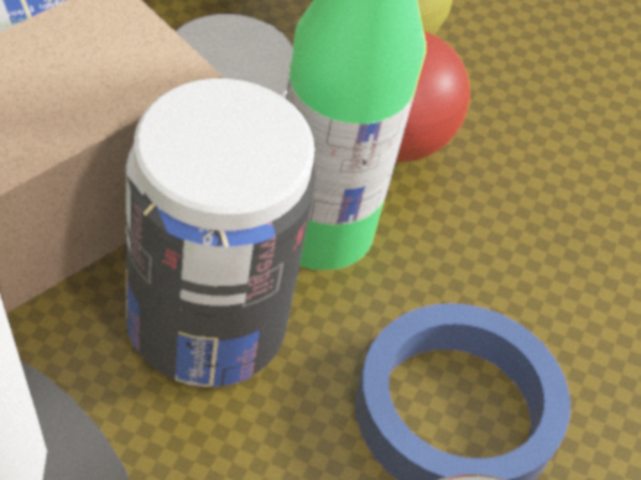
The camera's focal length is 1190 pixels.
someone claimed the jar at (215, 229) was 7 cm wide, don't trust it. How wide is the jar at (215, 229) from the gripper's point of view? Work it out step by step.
Depth: about 52.6 cm
Edges: (128, 232), (305, 232)
Size in the image = 305 - 128 = 177 px
Actual size = depth * size in the image / focal length = 52.6 * 177 / 1190 = 7.8 cm
